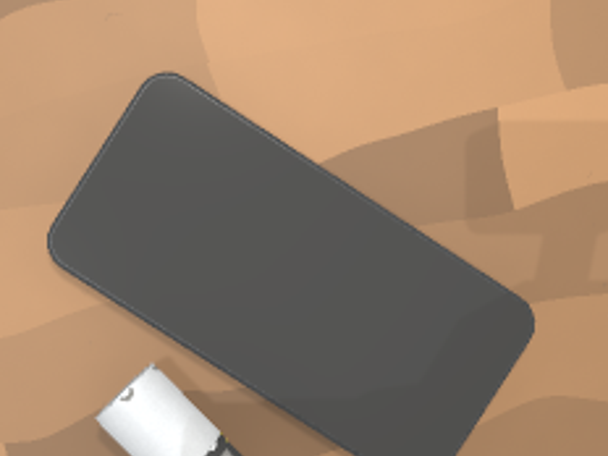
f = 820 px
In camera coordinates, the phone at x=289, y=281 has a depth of 27.6 centimeters.
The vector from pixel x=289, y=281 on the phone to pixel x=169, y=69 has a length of 8.3 centimeters.
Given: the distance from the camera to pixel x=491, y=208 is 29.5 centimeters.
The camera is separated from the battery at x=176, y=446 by 25.1 centimeters.
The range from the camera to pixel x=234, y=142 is 27.6 centimeters.
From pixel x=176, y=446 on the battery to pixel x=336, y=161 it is 11.1 centimeters.
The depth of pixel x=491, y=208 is 29.5 centimeters.
